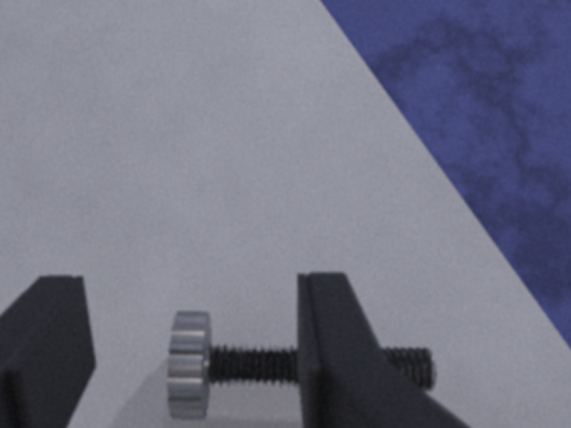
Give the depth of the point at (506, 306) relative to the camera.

It's 17 centimetres away.

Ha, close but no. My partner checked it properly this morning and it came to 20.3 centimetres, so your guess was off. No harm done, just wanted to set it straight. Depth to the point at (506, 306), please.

Depth: 20.3 centimetres.

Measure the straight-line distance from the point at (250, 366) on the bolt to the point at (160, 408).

Straight line: 4 centimetres.

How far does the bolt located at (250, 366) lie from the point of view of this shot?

That's 17 centimetres.

